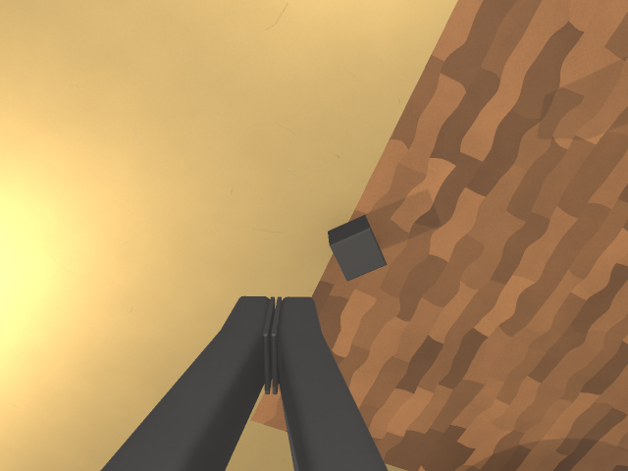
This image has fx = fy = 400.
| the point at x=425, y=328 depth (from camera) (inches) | 8.6 |
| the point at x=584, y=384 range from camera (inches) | 9.1 |
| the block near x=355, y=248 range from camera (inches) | 7 |
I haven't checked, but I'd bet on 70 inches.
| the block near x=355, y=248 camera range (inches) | 7 |
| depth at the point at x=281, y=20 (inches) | 6.4 |
